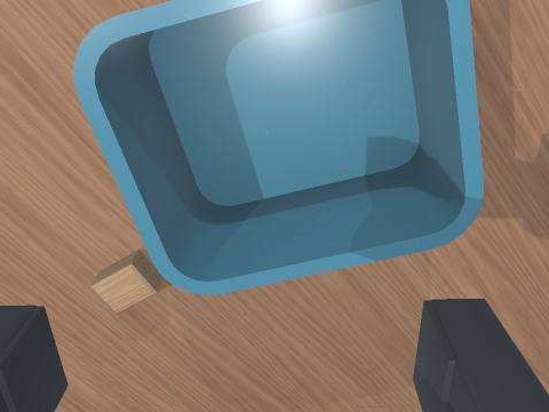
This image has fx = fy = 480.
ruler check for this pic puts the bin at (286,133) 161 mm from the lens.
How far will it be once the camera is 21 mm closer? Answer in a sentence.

Going by the figure you gave, it's 140 mm.

